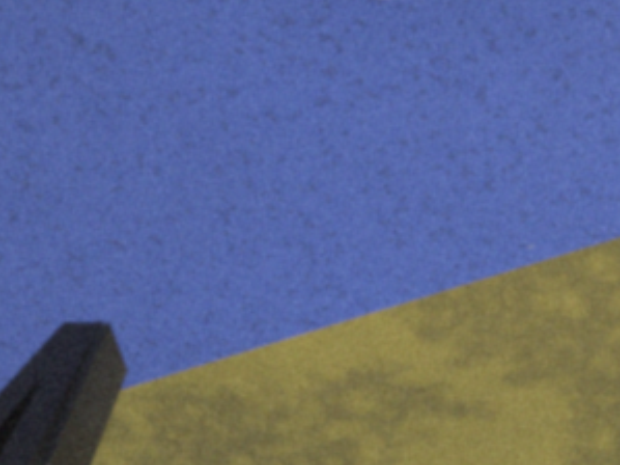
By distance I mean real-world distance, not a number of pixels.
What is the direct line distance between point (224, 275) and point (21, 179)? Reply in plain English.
That's roughly 5.5 cm.
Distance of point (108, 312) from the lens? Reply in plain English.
Depth: 25.2 cm.
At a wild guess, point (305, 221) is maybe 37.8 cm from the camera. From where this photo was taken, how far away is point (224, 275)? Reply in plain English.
It's 23.6 cm away.
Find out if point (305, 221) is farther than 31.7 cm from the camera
Nope
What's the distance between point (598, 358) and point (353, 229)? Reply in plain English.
Roughly 8.3 cm in a straight line.
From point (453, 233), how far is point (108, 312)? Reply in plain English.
My estimate is 10.1 cm.
